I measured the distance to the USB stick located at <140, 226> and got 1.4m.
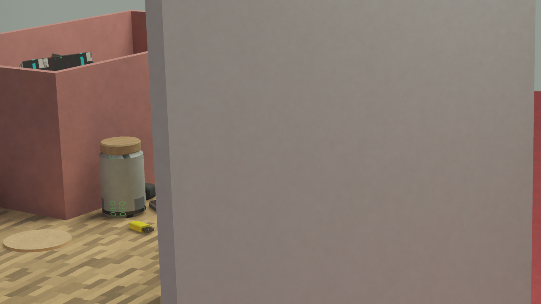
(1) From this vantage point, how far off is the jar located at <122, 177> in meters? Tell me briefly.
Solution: 1.4m from the camera.
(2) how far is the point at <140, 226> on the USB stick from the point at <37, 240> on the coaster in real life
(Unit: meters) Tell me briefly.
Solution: Straight line: 0.1m.
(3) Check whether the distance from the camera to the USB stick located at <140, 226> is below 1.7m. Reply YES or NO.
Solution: YES.
